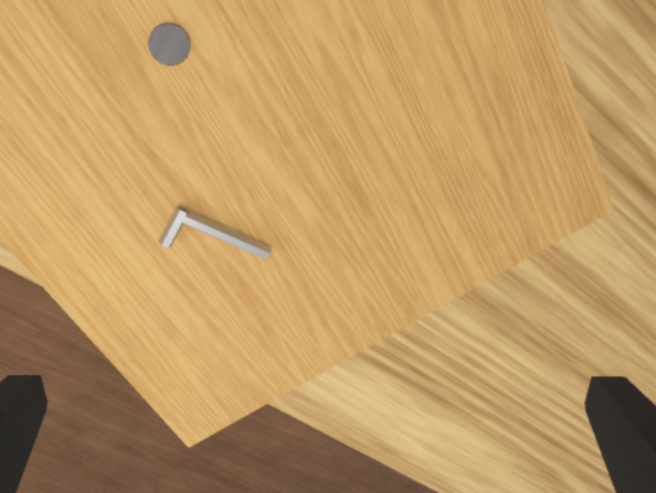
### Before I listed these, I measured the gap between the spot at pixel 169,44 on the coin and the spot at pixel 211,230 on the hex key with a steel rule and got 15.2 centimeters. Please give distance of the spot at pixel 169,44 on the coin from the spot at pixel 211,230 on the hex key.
I get 15.2 centimeters.

